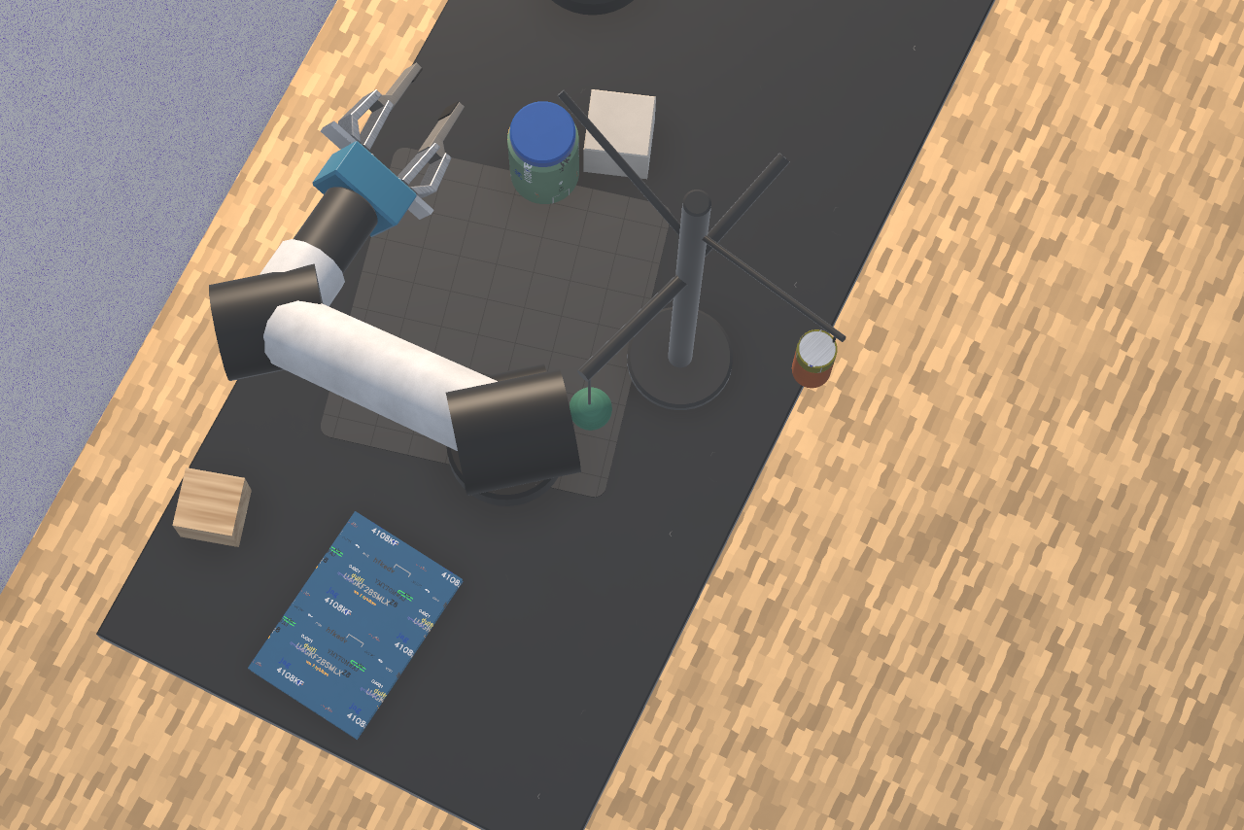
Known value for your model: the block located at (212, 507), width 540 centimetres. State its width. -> That 540 centimetres doesn't fit this picture. I'd estimate 7 centimetres.
